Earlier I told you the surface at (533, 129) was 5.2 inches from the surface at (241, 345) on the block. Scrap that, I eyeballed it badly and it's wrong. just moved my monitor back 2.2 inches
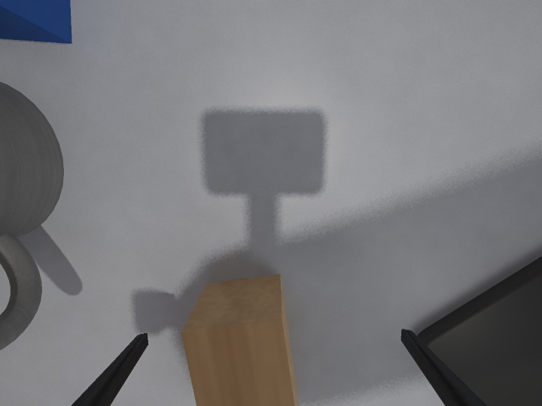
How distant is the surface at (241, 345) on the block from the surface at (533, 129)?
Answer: Approx. 6 inches.
